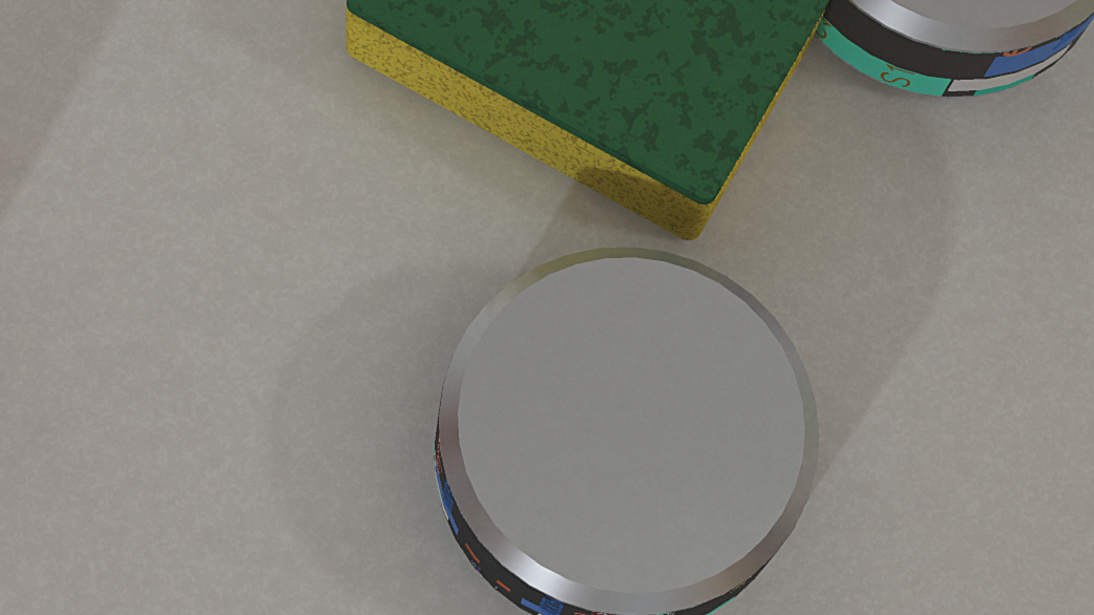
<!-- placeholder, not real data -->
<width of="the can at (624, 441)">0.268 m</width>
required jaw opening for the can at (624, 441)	0.084 m.
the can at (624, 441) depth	0.503 m.
